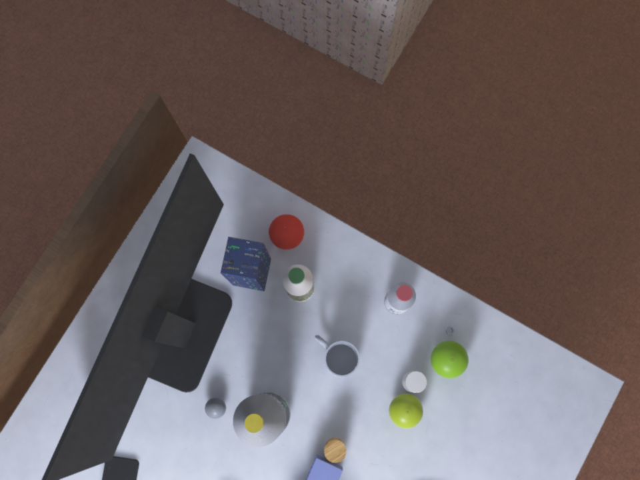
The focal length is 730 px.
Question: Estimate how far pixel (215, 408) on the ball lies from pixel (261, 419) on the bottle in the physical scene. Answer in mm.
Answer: about 292 millimetres

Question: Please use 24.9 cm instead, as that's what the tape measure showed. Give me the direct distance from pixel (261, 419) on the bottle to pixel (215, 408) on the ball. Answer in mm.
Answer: 249 millimetres

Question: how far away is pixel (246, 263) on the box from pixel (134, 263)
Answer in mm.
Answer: about 273 millimetres

